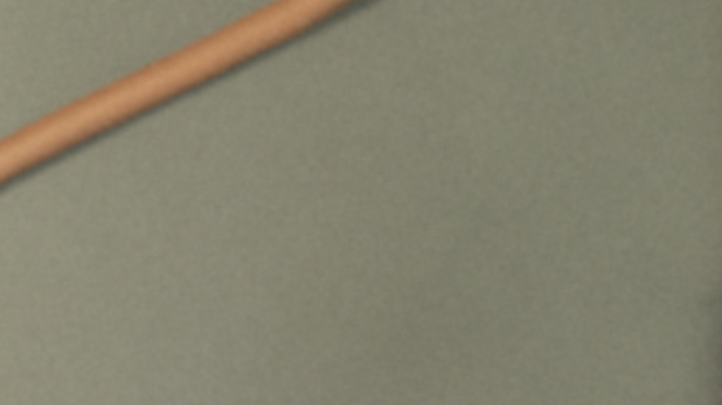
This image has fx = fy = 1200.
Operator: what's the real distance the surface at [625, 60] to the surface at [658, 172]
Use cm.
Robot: 1.3 centimeters
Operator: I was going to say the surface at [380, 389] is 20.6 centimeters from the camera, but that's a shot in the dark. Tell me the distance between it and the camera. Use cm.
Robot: 13.2 centimeters
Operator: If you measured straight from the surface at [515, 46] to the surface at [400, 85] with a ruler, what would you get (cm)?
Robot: 1.3 centimeters
